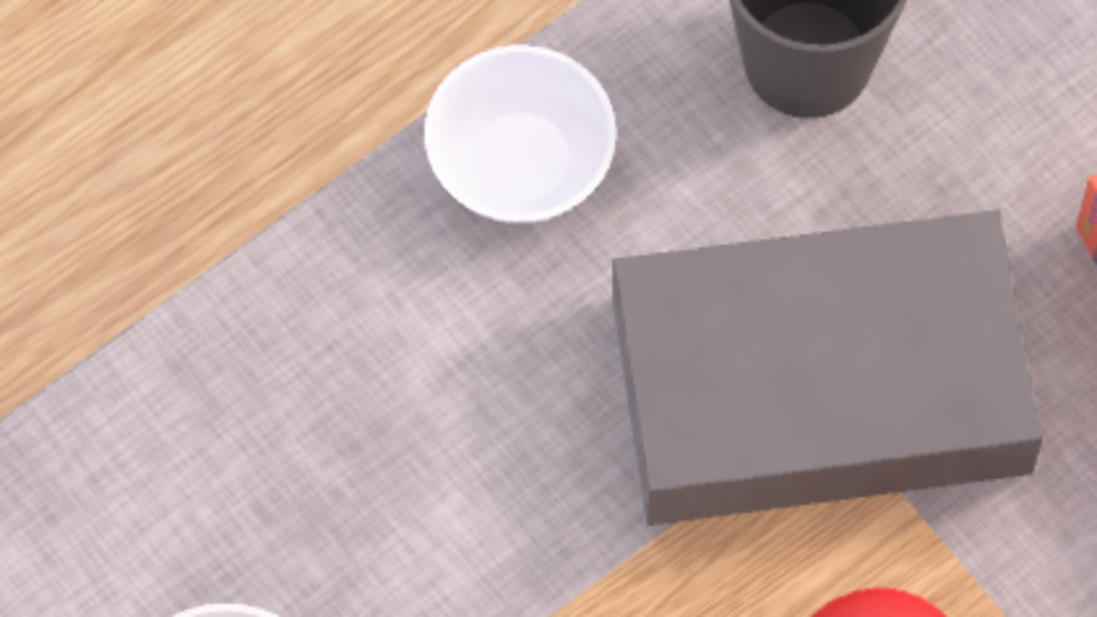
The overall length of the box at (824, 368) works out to 0.17 meters.
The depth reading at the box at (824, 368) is 1.93 meters.
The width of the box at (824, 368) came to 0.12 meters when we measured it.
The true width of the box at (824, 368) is 0.12 meters.
